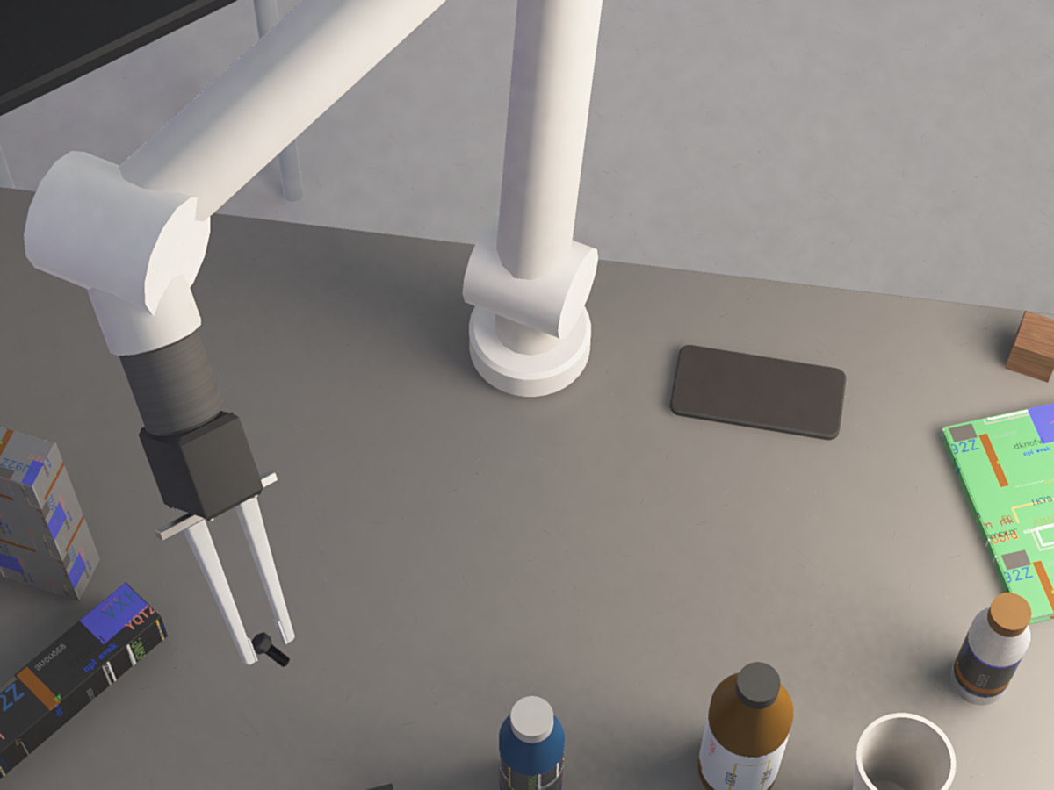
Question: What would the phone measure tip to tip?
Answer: About 0.14 m

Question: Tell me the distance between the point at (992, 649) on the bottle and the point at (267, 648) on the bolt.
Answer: About 0.54 m

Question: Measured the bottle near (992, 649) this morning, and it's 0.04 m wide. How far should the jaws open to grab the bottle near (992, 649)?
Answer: 0.04 m

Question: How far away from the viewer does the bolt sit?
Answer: About 1.25 m

